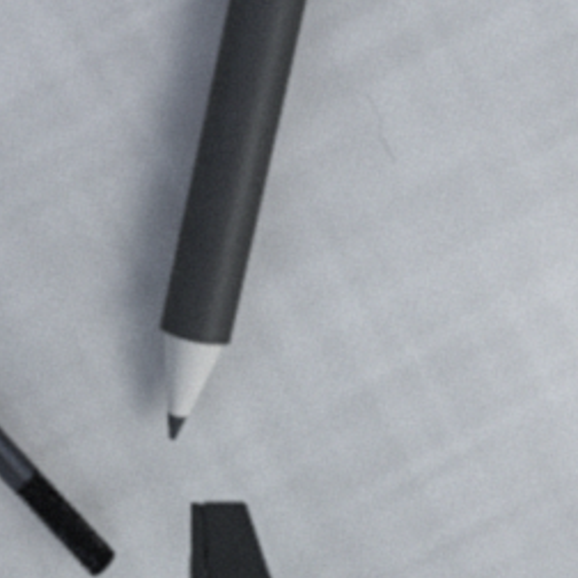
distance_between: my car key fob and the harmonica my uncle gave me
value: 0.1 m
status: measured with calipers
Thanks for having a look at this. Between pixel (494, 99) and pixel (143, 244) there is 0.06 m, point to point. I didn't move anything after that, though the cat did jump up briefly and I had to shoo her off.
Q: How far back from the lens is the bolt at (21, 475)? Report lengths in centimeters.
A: ~12.1 centimeters.
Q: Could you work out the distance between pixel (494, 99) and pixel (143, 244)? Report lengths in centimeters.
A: 6 centimeters.
